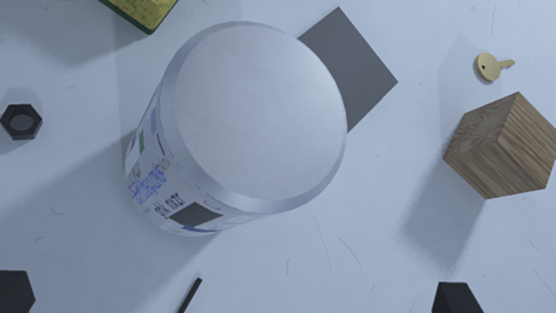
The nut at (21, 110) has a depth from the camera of 22.6 cm.
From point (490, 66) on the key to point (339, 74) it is 15.5 cm.
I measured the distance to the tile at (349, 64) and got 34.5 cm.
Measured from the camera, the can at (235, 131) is 16.6 cm away.
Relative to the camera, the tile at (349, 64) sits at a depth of 34.5 cm.
